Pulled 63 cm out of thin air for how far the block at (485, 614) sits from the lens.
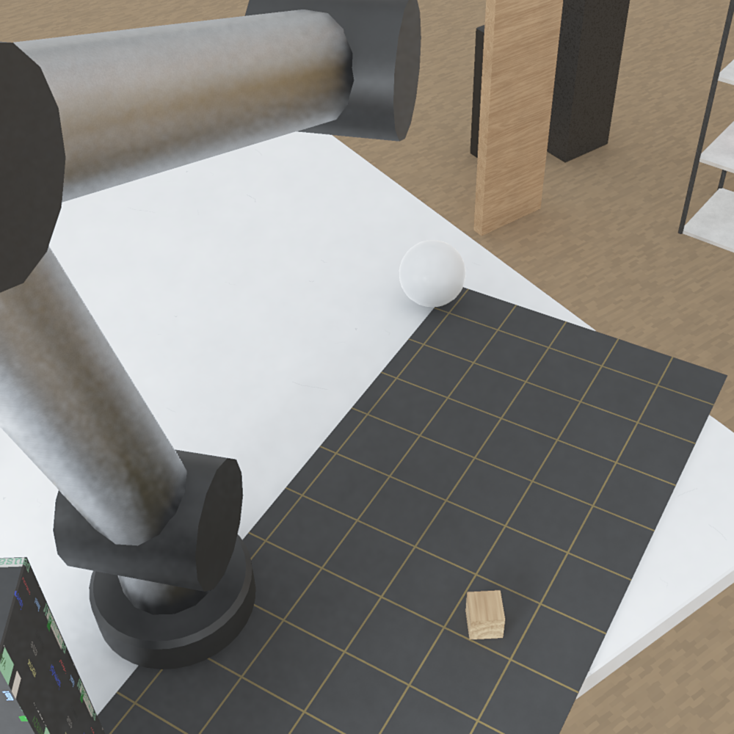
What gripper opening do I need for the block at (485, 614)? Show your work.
Depth: about 72.0 cm
Edges: (467, 615), (503, 613)
Size in the image = sqrt((503 - 467)^2 + (615 - 613)^2) = 36 px
Focal length: about 1000 px
Actual size = depth * size in the image / focal length = 72.0 * 36 / 1000 = 2.6 cm
